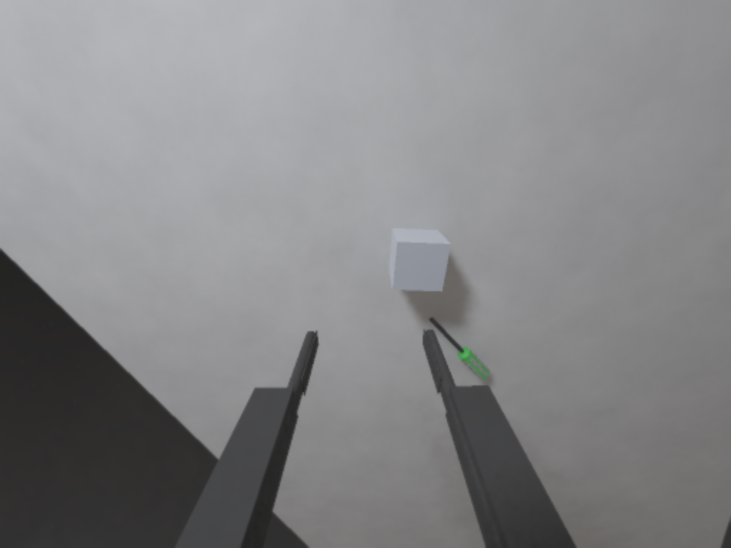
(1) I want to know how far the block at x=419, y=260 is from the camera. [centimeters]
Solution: 21.4 centimetres
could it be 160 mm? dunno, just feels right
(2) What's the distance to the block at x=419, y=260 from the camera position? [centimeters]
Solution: 21.4 centimetres
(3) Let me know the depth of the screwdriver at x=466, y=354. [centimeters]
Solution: 29.1 centimetres
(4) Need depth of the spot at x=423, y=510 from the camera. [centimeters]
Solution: 45.2 centimetres
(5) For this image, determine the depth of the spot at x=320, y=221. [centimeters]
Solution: 24.4 centimetres
